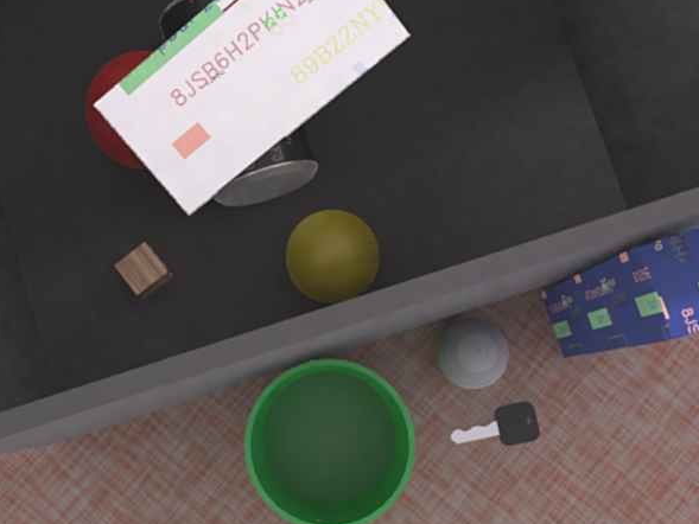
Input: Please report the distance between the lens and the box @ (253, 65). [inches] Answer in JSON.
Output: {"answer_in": 17.3}
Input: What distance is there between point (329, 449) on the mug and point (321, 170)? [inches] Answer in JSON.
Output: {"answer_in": 7}
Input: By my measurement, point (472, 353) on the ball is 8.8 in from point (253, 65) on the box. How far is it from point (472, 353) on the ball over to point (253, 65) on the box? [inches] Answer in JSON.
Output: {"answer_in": 8.8}
